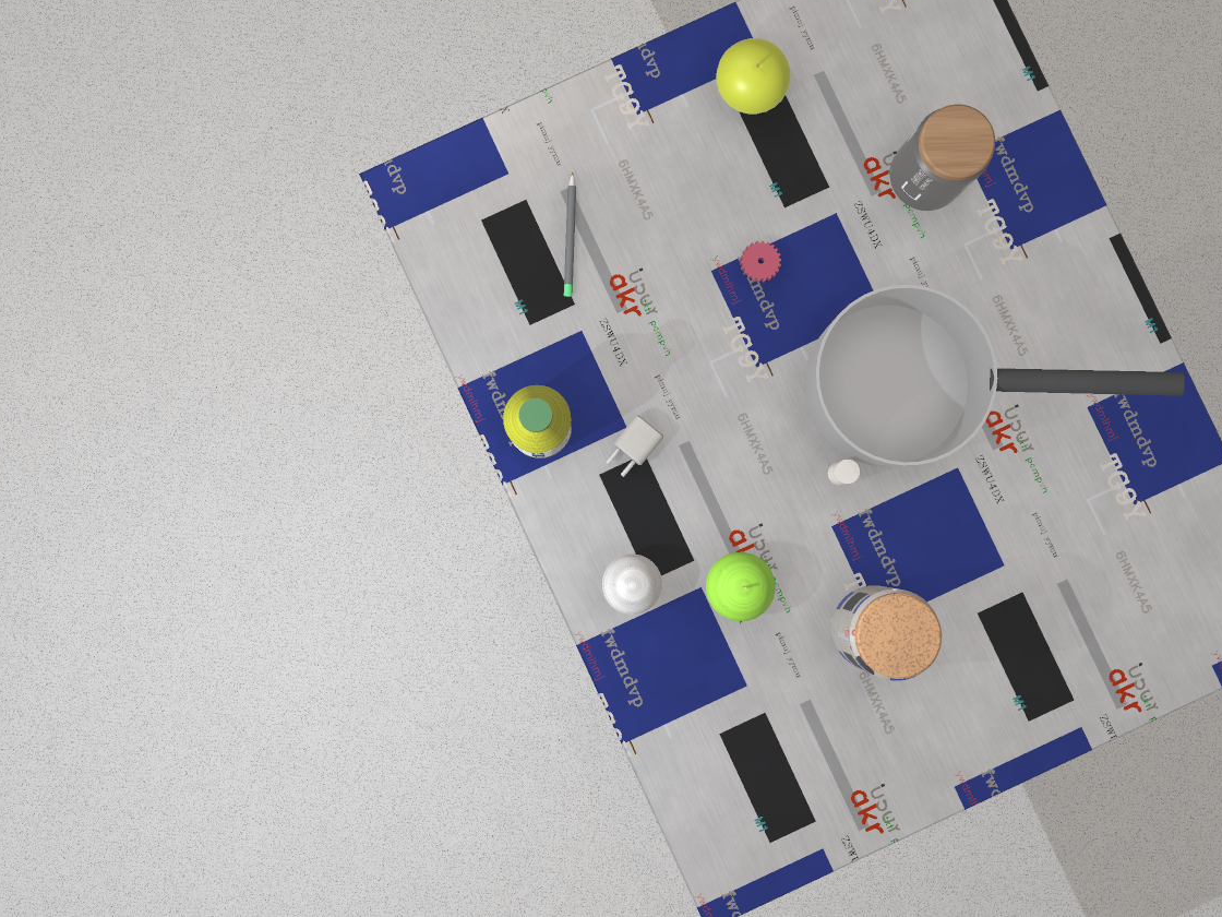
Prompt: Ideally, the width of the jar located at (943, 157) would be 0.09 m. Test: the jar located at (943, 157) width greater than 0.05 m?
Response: Yes.

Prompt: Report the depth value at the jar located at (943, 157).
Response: 1.43 m.

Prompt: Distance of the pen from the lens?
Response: 1.56 m.

